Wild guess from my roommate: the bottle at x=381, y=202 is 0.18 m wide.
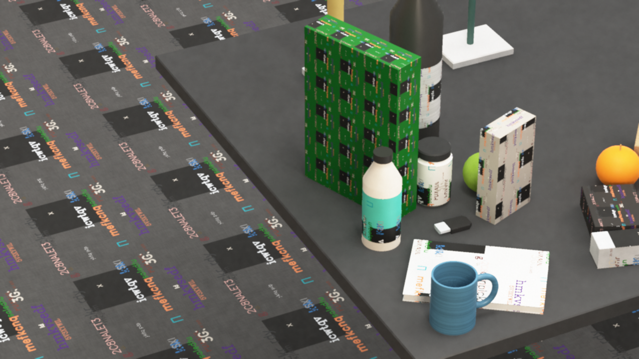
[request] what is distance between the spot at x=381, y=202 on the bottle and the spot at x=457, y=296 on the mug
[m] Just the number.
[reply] 0.23
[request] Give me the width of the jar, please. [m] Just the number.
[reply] 0.05
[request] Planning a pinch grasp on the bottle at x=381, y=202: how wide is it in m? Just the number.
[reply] 0.06
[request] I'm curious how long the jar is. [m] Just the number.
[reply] 0.11
